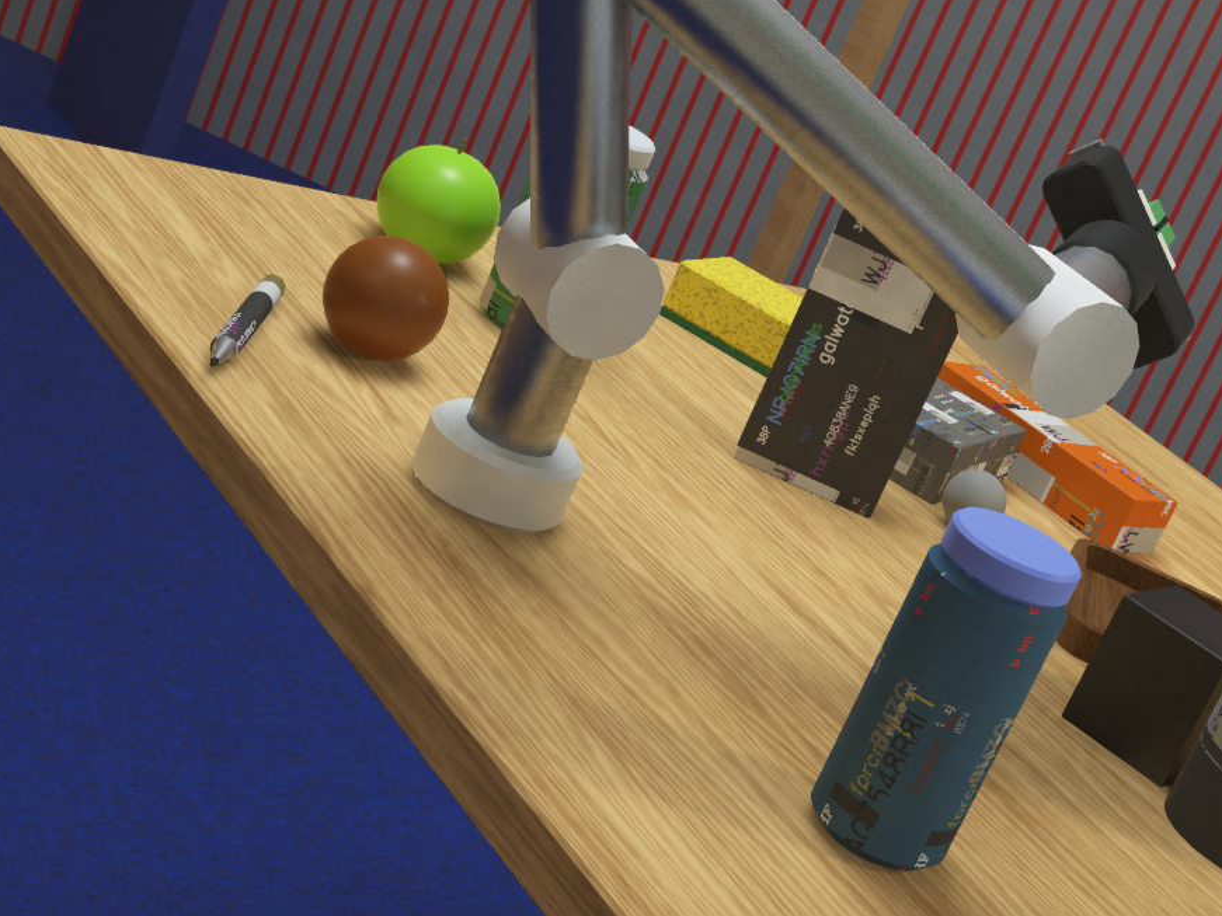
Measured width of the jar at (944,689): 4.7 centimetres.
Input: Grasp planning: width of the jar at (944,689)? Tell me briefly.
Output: The jar at (944,689) measures 4.7 centimetres across.
